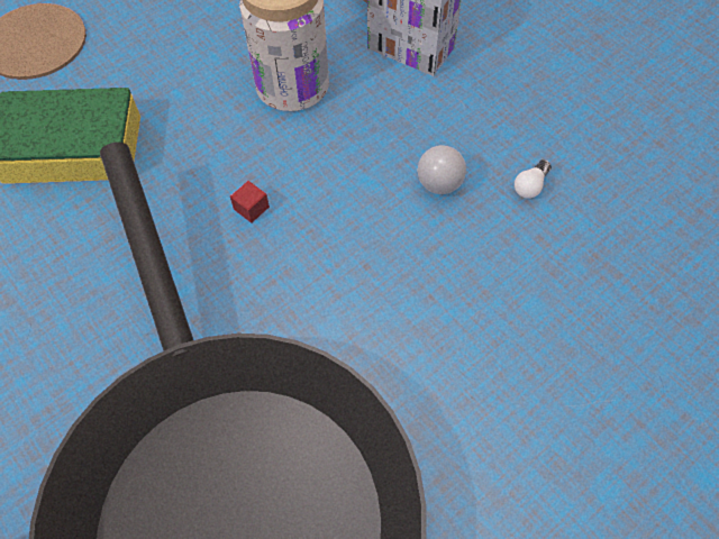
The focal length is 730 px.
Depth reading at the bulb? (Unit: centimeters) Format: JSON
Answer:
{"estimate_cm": 58.8}
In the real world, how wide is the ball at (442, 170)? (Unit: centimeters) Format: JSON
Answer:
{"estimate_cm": 3.8}
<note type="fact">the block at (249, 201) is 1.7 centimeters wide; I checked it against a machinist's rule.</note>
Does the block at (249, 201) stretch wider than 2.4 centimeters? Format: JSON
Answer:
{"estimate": false}
